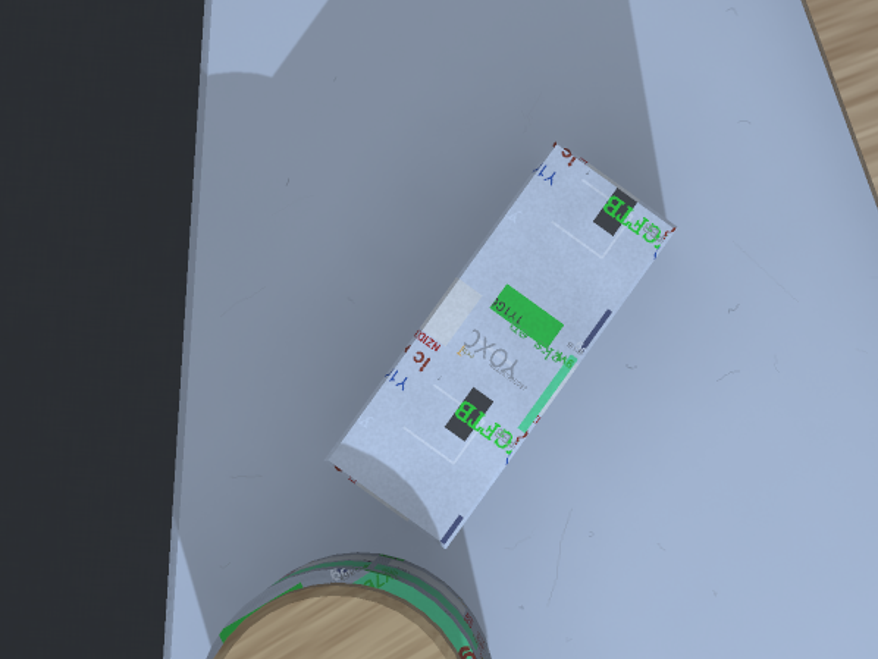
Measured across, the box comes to 3.3 centimetres.
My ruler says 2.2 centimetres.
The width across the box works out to 2.2 centimetres.
